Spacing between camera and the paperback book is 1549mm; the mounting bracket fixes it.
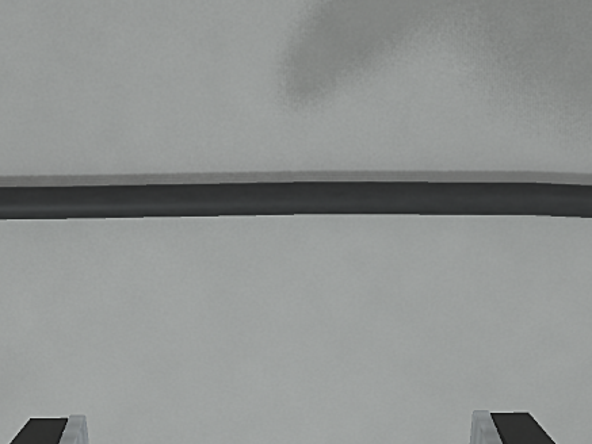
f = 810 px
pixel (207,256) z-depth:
177mm.
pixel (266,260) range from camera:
178mm.
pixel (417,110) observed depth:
166mm.
